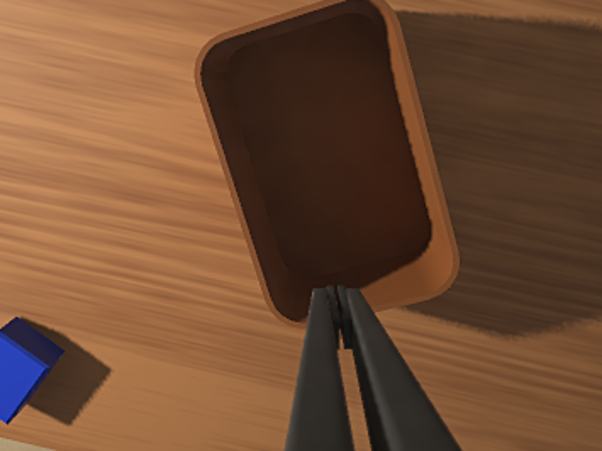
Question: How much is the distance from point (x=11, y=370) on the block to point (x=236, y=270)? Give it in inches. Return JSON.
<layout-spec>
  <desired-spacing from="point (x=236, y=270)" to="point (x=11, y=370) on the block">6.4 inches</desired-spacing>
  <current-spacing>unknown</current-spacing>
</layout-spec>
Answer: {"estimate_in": 5.1}

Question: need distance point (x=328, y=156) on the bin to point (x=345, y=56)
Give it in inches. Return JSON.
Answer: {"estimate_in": 1.9}

